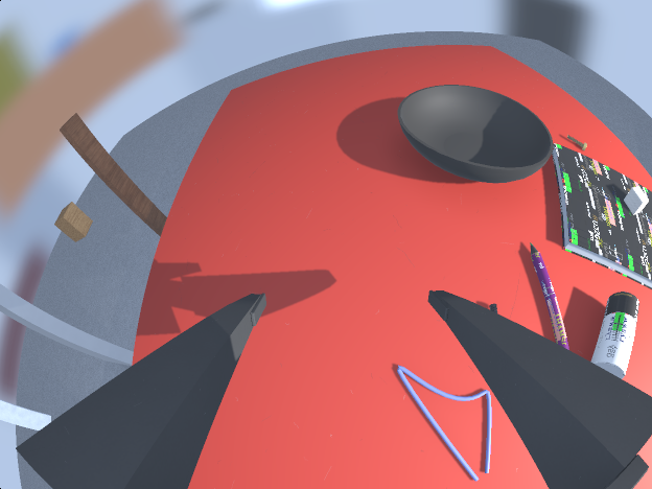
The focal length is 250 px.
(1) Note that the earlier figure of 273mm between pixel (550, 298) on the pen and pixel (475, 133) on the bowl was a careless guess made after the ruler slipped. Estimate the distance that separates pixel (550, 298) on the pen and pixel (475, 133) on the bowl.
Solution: About 208mm, straight-line.
